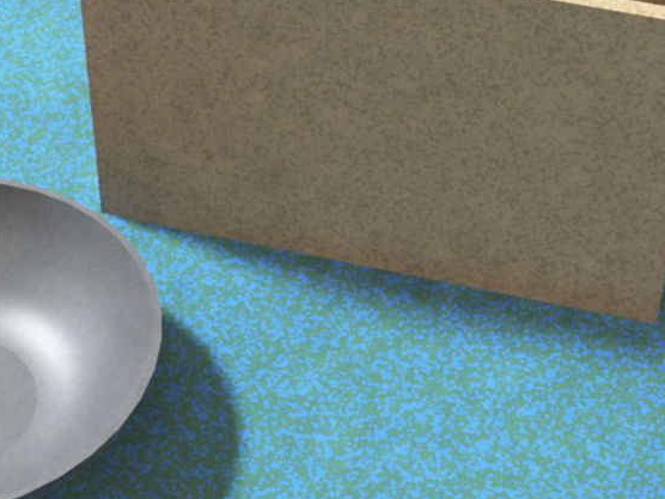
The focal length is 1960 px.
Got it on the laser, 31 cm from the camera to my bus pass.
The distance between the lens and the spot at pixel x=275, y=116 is 84 cm.
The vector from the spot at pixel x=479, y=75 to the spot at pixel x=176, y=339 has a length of 18 cm.
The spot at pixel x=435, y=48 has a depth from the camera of 79 cm.
